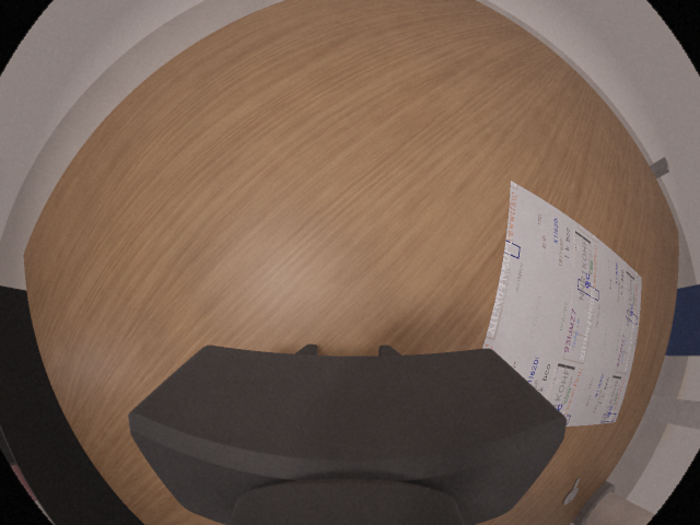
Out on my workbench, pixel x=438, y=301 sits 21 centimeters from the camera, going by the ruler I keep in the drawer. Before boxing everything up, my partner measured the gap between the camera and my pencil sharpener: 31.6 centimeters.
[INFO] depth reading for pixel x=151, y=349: 19.1 centimeters.
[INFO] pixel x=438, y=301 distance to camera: 21 centimeters.
